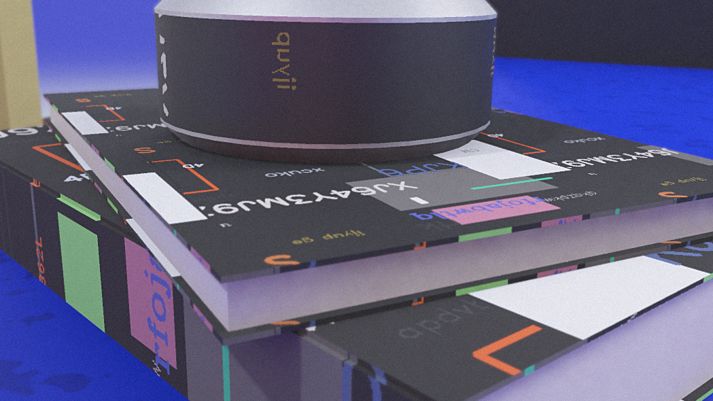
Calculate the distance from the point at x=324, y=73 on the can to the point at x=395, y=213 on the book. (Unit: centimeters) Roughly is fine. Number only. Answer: 4
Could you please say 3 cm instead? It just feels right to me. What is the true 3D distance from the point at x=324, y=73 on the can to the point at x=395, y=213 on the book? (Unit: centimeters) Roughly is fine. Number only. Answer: 4
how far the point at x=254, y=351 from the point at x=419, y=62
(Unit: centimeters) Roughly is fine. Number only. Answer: 7
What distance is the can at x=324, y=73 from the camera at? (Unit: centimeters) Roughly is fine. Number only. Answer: 16
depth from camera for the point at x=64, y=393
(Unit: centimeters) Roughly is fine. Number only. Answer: 14
